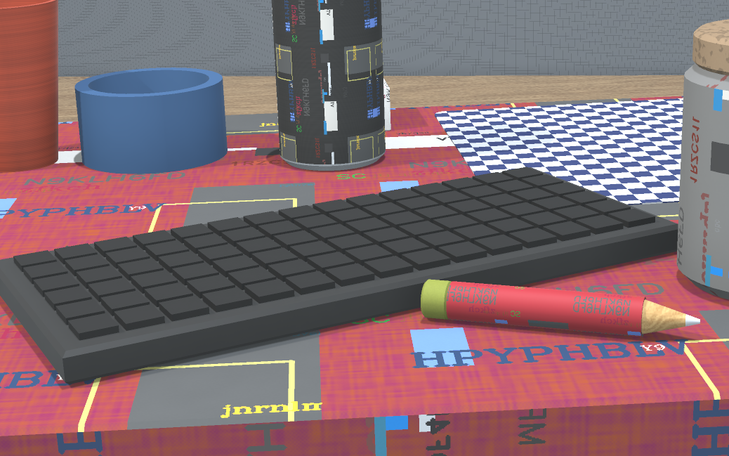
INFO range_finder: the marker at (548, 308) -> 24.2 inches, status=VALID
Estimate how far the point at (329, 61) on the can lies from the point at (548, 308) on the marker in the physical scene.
Straight line: 12.8 inches.
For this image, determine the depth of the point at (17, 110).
The camera is 36.2 inches from the point at (17, 110).
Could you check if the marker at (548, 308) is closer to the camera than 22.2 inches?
No.
